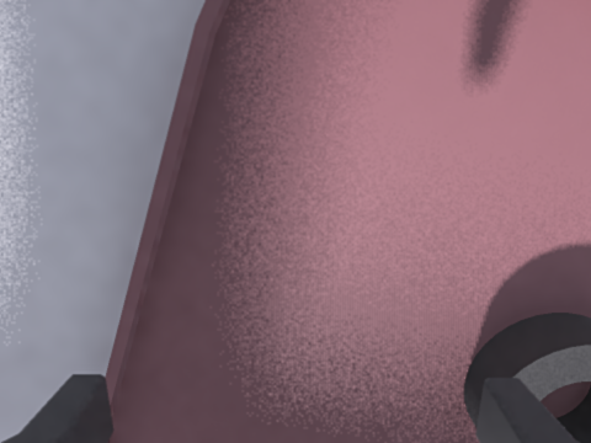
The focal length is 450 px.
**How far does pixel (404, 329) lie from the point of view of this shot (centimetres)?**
15.5

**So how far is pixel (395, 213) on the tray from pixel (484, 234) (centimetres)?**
3

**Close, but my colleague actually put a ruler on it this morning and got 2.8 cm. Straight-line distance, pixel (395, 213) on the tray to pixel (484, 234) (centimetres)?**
2.8

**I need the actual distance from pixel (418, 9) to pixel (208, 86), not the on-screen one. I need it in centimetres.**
5.9

